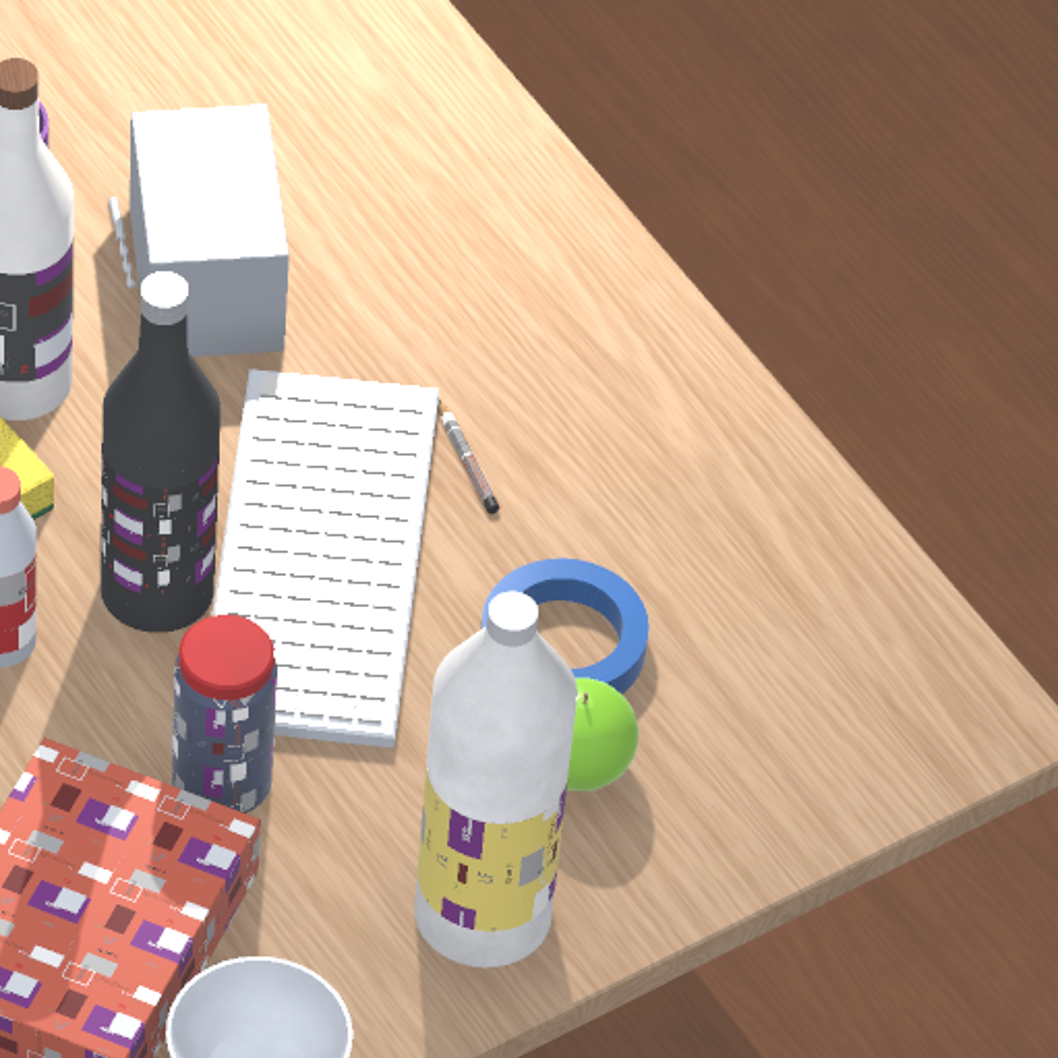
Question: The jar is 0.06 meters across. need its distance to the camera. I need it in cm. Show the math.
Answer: Physical size ≈ 6.0 cm (your figure)
Edges: (175, 711), (274, 715)
Size in pixels = √((274 - 175)² + (715 - 711)²) = 99 px
Focal length ≈ 6080 px
Distance = focal length × physical size / size in pixels = 6080 × 6.0 / 99 = 368.5 cm
